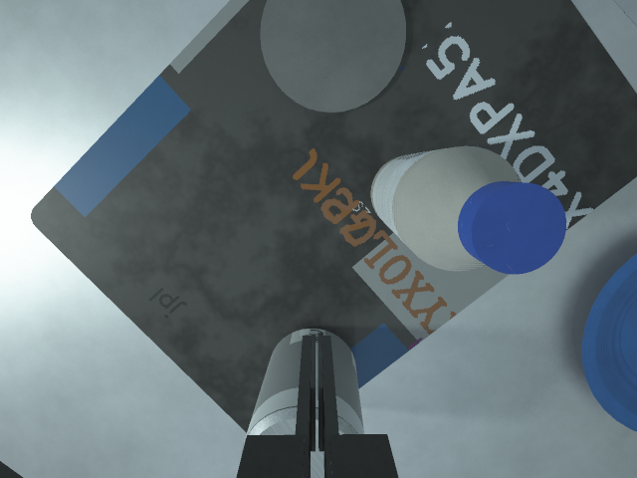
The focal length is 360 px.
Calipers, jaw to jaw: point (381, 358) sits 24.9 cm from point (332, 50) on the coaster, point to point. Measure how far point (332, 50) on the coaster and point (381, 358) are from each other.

24.9 cm

